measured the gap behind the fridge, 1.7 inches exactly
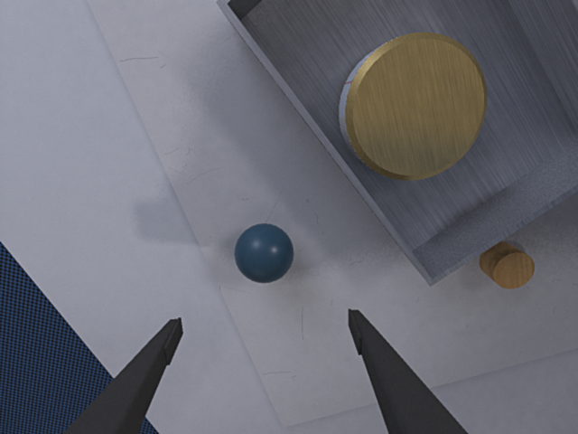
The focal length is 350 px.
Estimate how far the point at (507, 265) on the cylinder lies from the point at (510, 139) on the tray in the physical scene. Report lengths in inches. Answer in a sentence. The segment joining the point at (510, 139) on the tray and the point at (507, 265) on the cylinder has a length of 4 inches.
